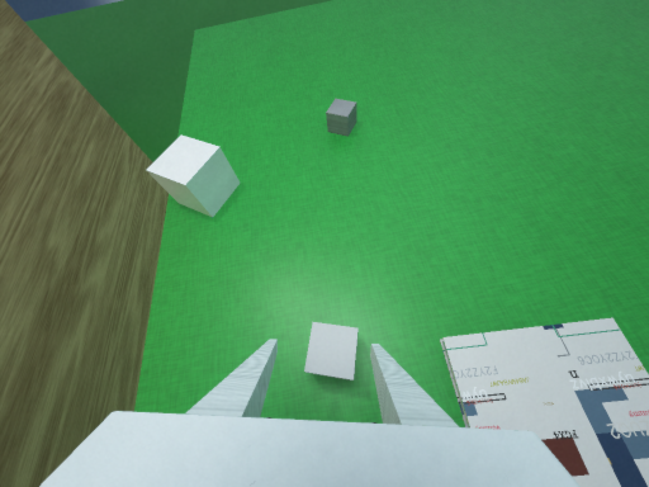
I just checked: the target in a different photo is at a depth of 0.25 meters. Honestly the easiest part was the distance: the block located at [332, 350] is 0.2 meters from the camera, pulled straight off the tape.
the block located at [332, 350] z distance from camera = 0.2 meters.
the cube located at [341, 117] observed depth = 0.34 meters.
